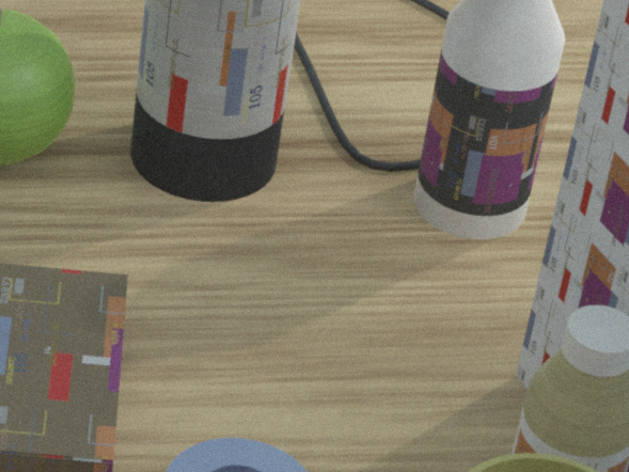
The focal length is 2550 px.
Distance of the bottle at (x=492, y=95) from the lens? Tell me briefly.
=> 48.7 inches or so.
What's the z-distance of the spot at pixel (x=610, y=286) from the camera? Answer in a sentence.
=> The depth is 44.3 inches.
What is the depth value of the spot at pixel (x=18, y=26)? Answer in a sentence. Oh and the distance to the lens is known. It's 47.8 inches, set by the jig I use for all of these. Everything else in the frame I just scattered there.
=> It's 47.8 inches, as stated.
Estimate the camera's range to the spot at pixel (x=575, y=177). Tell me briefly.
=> 42.8 inches.
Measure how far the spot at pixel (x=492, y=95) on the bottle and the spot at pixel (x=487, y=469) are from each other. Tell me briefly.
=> Straight line: 10.4 inches.
